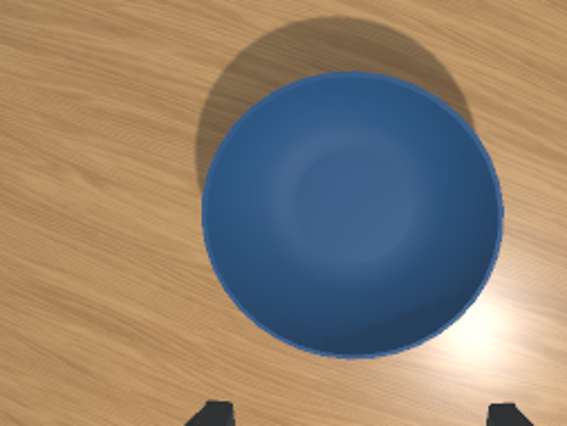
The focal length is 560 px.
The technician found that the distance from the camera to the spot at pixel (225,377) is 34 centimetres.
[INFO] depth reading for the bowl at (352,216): 29.1 centimetres
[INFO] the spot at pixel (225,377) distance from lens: 34 centimetres
